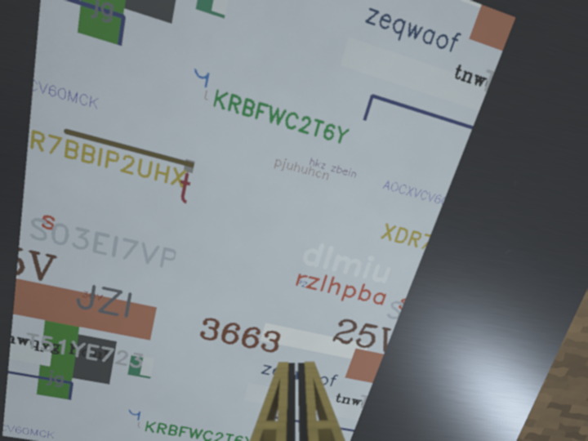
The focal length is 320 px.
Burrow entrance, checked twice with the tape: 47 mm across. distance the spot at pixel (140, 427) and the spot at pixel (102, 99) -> 191 mm.
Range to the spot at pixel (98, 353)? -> 185 mm.
